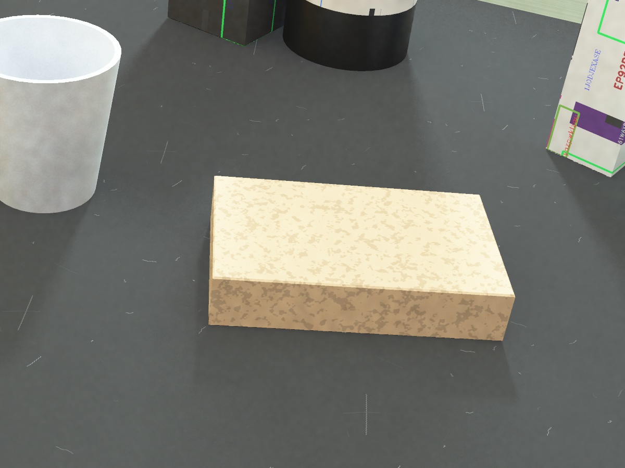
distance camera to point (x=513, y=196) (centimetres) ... 62.2
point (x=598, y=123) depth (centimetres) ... 64.4
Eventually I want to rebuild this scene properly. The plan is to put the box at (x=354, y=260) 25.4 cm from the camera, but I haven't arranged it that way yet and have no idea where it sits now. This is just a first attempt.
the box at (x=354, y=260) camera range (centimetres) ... 50.2
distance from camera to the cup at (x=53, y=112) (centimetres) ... 50.9
